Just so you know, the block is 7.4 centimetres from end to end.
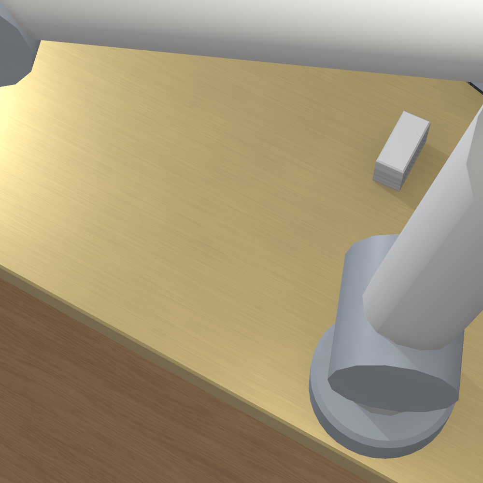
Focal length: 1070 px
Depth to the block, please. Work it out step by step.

True span ~ 7.4 cm (given)
Edges: (383, 184), (419, 117)
Span in pixels = sqrt((419 - 383)**2 + (184 - 117)**2) = 76 px
Distance from the camera = focal length * true span / span in pixels = 1070 * 7.4 / 76 = 104.2 cm
